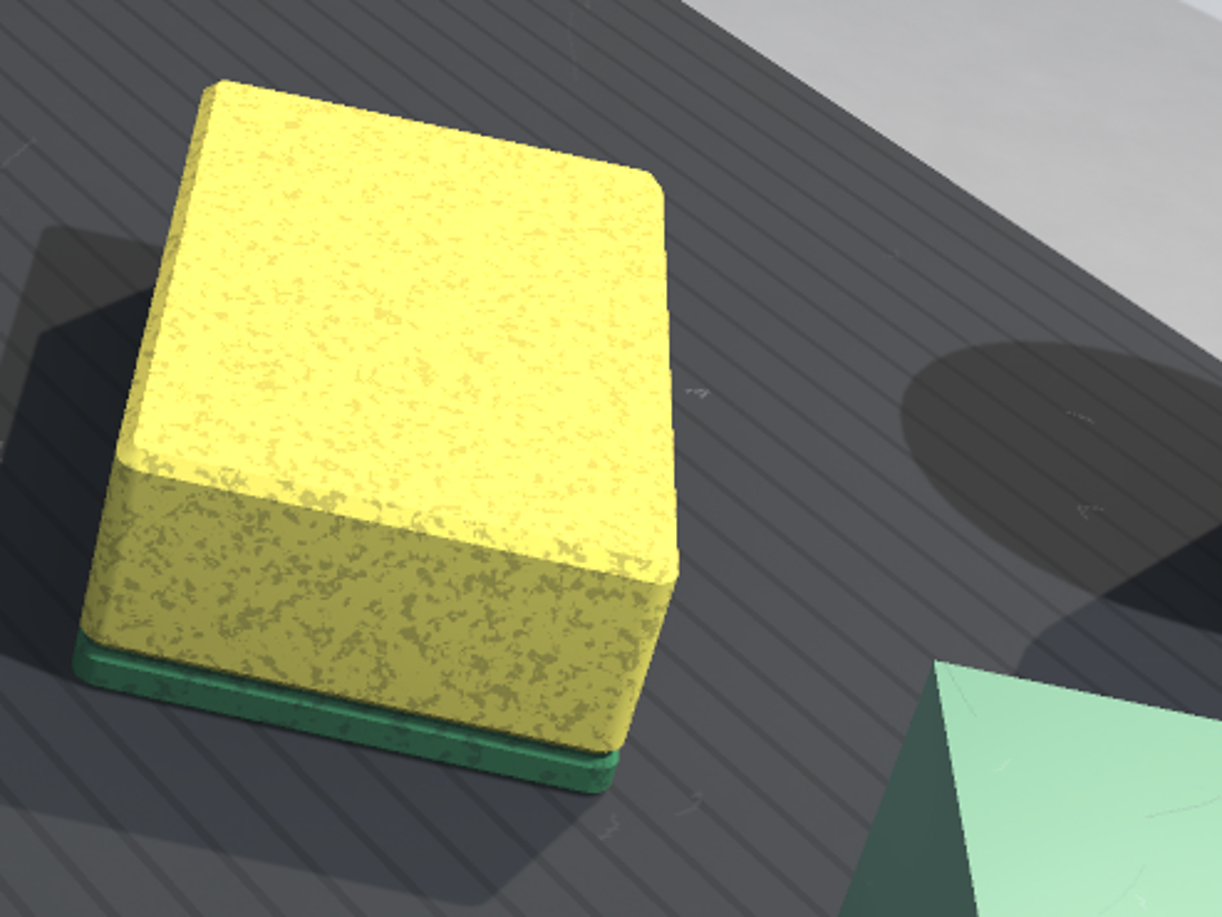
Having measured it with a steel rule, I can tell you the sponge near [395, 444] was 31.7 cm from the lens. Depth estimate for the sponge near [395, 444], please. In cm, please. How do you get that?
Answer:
Distance from the camera = 31.7 cm (given)
So the depth is 31.7 cm.
